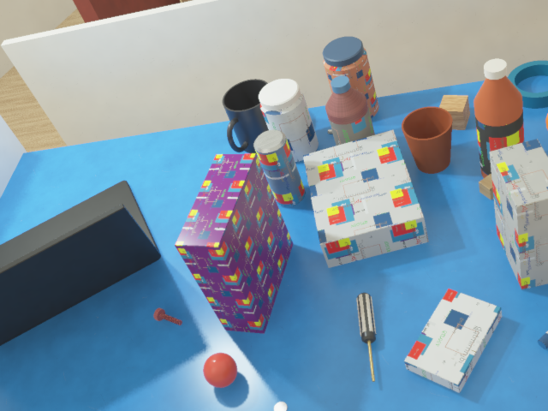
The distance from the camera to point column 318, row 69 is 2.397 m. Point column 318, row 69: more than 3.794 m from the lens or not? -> no
